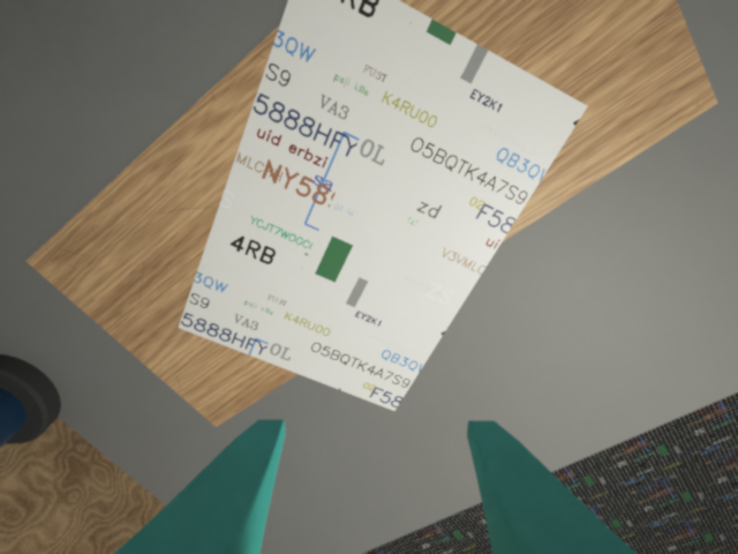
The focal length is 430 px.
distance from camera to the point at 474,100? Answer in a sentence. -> The distance between the lens and the point at 474,100 is 297 millimetres.
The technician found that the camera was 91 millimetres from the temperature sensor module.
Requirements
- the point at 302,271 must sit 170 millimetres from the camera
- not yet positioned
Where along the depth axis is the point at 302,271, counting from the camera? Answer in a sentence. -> The camera is separated from the point at 302,271 by 351 millimetres.
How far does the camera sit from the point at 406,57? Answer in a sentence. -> Measured from the camera, the point at 406,57 is 286 millimetres away.
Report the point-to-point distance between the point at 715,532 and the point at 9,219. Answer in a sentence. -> In the real scene, the point at 715,532 and the point at 9,219 are separated by 1967 millimetres, point to point.
